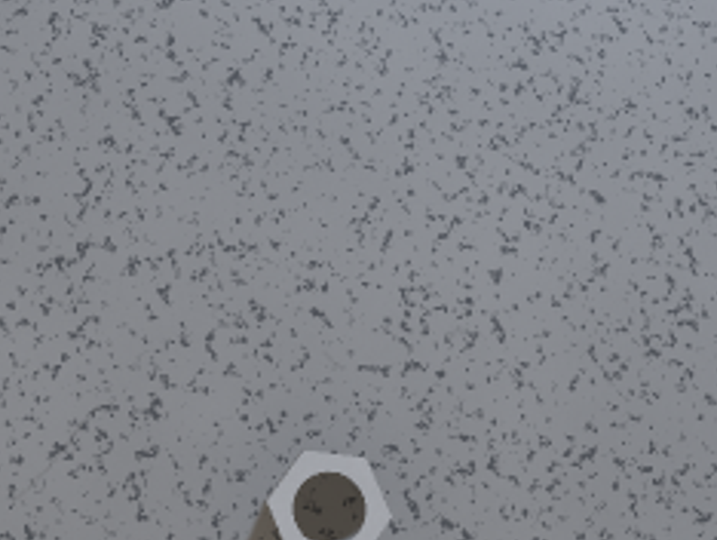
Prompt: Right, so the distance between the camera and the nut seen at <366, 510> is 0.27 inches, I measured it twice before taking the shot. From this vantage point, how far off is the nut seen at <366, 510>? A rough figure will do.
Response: About 6 inches, going by the photo. Is 0.27 inches a typo?

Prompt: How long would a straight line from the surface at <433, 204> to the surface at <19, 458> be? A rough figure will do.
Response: About 4 inches

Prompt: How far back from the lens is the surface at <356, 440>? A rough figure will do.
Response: About 7 inches

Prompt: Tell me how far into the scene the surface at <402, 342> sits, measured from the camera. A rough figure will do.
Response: About 7 inches

